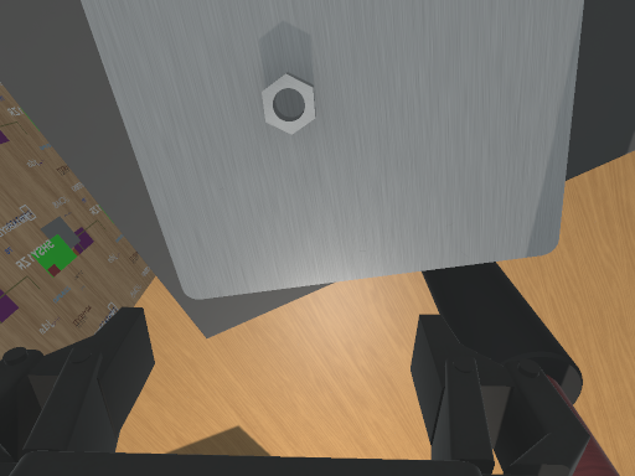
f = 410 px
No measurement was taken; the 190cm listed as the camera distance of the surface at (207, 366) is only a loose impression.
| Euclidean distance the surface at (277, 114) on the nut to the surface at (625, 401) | 191.1cm |
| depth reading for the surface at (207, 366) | 152.3cm |
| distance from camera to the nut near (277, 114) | 26.5cm |
